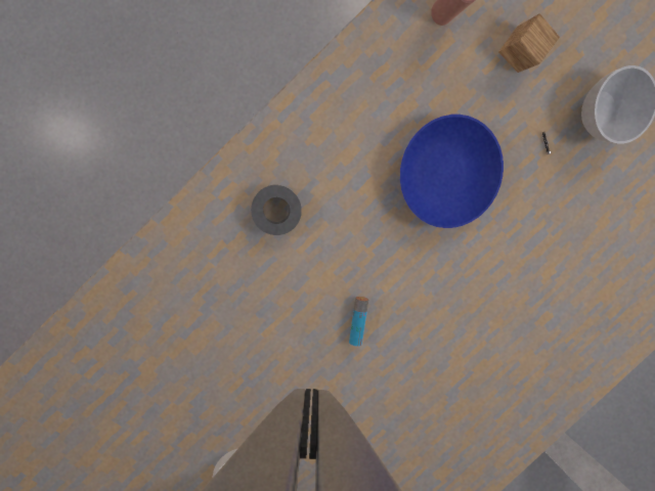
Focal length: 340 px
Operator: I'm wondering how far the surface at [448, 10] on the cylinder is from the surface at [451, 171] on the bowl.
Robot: 17.9cm.
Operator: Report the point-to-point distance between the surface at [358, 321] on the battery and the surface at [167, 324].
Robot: 24.5cm.
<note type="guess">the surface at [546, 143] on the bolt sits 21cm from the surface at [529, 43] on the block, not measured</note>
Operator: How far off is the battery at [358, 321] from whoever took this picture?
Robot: 45.3cm.
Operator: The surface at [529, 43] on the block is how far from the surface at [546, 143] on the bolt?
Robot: 13.2cm.
